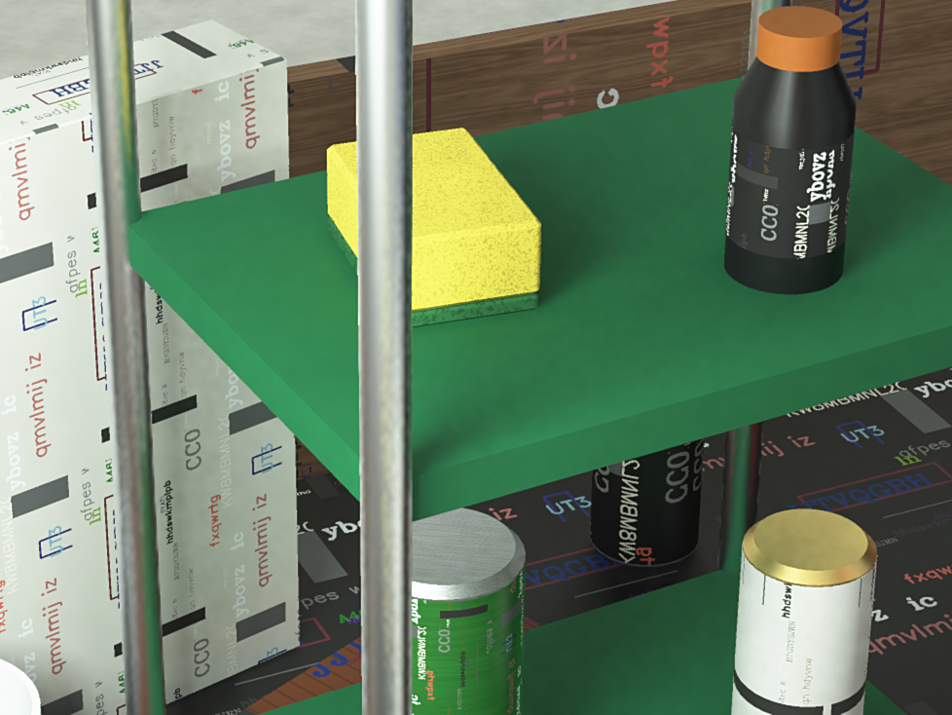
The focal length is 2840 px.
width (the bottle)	44 millimetres
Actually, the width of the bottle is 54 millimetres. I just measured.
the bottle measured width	54 millimetres
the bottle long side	130 millimetres
